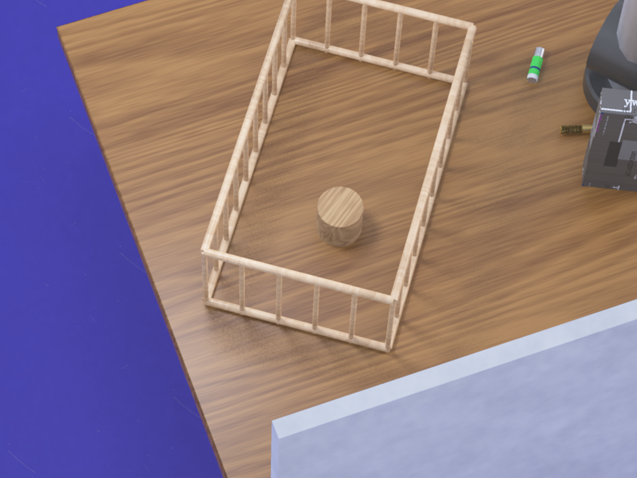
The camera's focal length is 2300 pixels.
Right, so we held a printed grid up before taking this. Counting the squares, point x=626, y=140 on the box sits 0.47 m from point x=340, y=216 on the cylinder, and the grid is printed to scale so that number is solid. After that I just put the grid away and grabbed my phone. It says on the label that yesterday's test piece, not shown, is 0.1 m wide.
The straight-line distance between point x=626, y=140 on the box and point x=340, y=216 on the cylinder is 0.47 m.
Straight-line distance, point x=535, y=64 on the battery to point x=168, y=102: 0.62 m.
